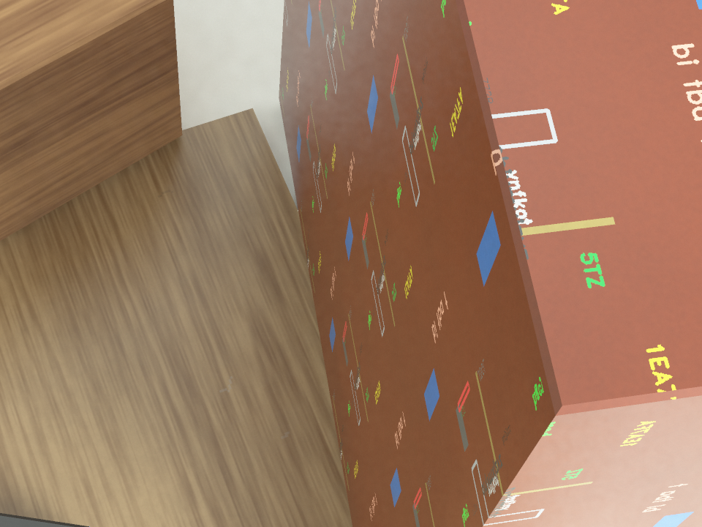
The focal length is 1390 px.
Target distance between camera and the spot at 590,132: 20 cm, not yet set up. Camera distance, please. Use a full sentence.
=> In camera coordinates, the spot at 590,132 has a depth of 16.8 cm.
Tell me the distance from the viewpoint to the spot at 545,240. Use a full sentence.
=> The z-distance from the camera to the spot at 545,240 is 16.1 cm.
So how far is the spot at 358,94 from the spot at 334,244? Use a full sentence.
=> From the spot at 358,94 to the spot at 334,244 it is 6.6 cm.
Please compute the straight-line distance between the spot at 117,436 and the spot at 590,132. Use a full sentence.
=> The straight-line distance between the spot at 117,436 and the spot at 590,132 is 21.9 cm.
